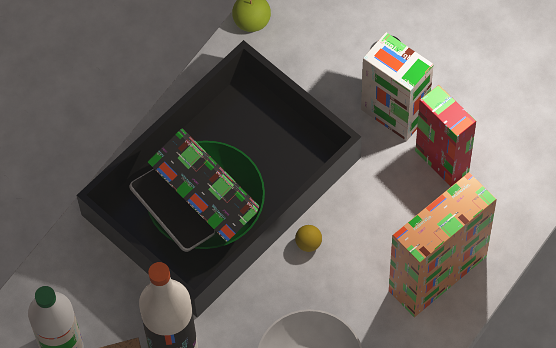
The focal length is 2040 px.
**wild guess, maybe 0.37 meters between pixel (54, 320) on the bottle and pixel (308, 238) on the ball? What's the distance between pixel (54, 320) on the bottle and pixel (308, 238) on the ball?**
0.44 meters.

